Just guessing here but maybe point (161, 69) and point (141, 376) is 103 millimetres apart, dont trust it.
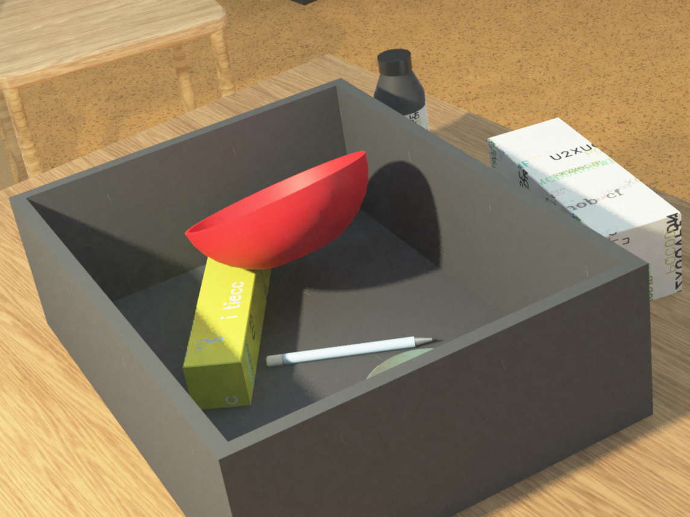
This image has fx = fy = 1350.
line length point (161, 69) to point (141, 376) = 2697 millimetres
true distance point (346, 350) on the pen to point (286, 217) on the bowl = 113 millimetres
